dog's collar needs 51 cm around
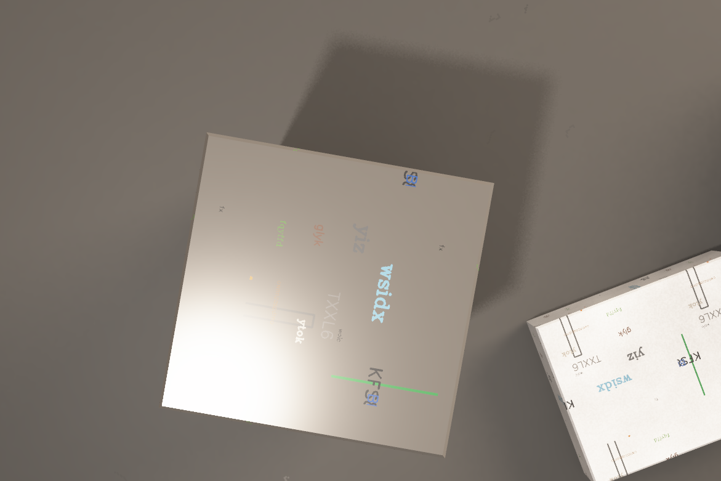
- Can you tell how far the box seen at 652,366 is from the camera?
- 47.5 cm
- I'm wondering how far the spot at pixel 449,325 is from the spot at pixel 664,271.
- 22.8 cm
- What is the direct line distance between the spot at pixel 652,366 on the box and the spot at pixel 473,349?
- 7.5 cm
